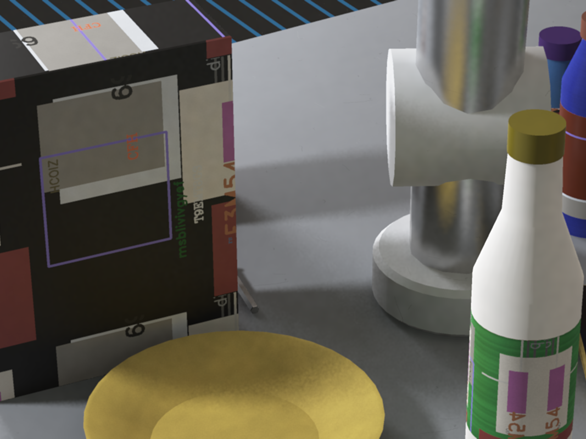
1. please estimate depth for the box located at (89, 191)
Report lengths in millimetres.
Approx. 1197 mm
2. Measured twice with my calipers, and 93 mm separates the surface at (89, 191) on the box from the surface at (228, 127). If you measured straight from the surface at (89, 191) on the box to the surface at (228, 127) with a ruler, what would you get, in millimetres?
93 mm
